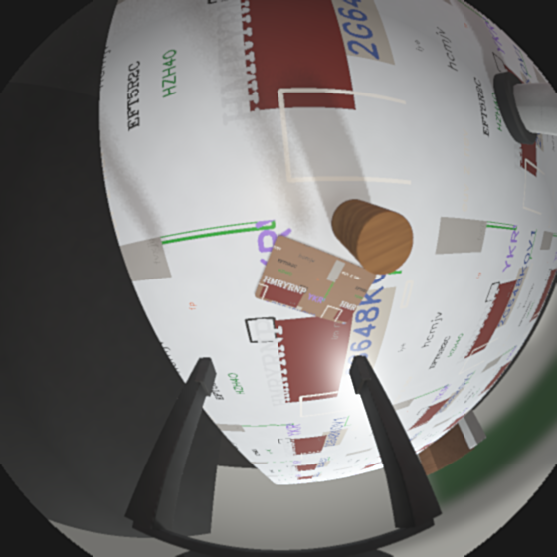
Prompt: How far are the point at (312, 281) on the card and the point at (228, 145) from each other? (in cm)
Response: 11.4cm

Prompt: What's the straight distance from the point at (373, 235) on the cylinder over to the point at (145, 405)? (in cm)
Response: 76.7cm

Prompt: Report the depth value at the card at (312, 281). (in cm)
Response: 15.6cm

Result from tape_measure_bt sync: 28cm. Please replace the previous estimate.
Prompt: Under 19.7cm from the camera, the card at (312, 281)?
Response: No

